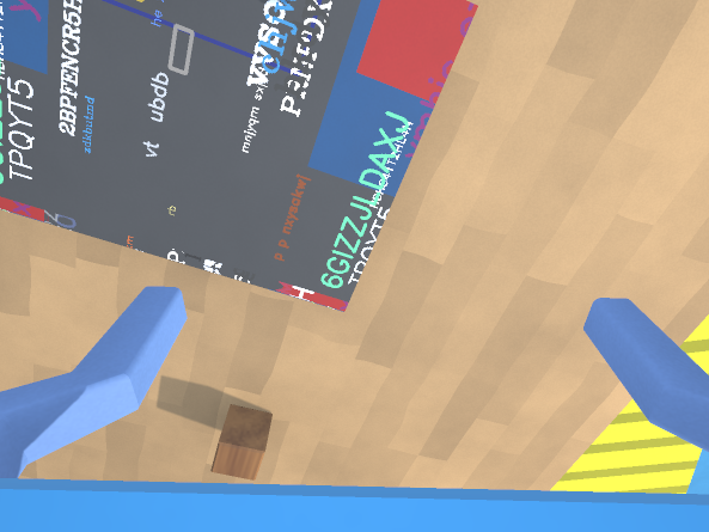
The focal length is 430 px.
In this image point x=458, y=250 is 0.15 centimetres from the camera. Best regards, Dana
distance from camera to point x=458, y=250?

It looks closer to 19.2 centimetres, so I'd double-check that 0.15 centimetres.

